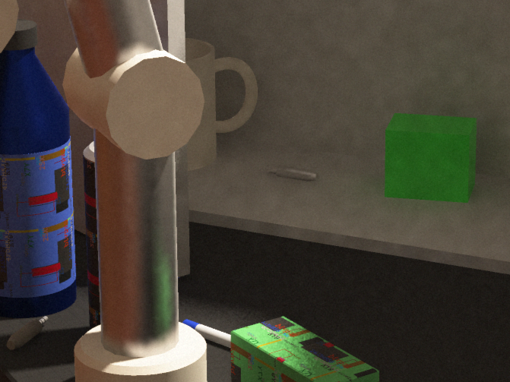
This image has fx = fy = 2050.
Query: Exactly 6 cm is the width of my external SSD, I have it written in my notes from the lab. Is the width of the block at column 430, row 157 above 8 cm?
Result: no
